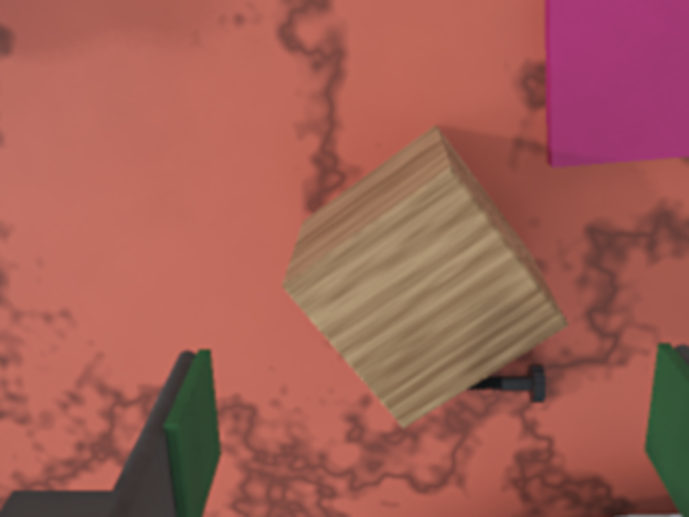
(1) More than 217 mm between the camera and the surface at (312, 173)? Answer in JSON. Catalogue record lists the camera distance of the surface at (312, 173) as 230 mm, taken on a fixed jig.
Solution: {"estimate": true}
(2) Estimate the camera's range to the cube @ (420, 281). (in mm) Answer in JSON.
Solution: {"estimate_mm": 184}
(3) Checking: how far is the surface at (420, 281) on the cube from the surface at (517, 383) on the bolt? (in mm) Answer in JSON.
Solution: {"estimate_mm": 81}
